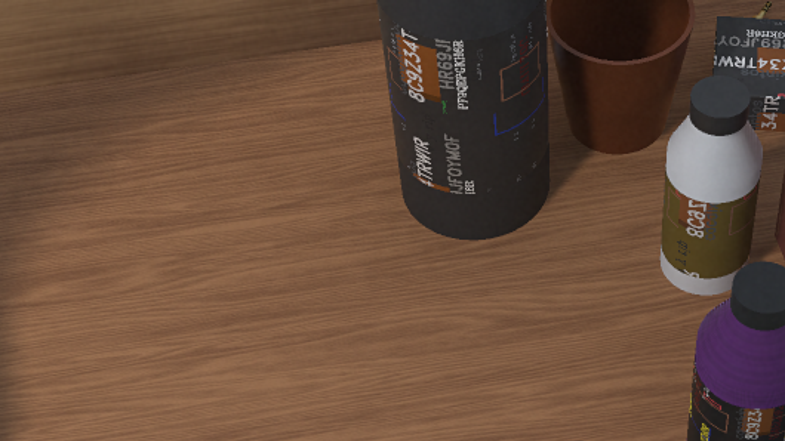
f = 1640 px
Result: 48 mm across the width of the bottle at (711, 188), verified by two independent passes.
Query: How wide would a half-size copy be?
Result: That would be 24 mm.
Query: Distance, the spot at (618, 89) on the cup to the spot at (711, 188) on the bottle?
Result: I get 111 mm.
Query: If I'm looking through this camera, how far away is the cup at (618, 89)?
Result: The depth is 927 mm.
